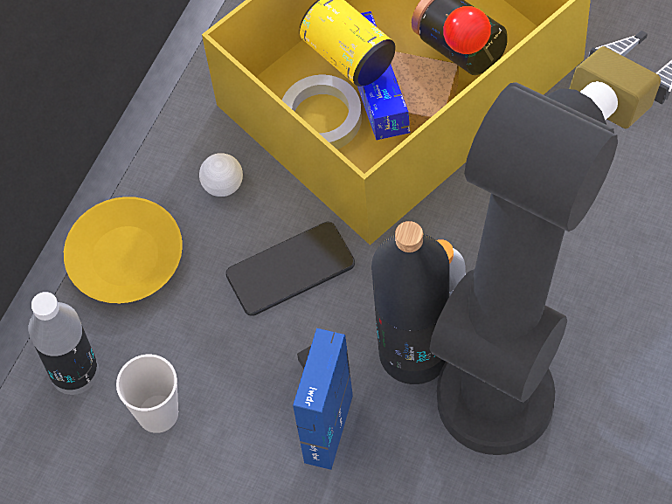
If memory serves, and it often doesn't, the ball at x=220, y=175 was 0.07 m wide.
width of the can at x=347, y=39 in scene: 0.07 m
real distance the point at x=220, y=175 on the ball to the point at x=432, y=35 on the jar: 0.33 m
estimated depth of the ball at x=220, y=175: 2.3 m
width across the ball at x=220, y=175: 0.06 m
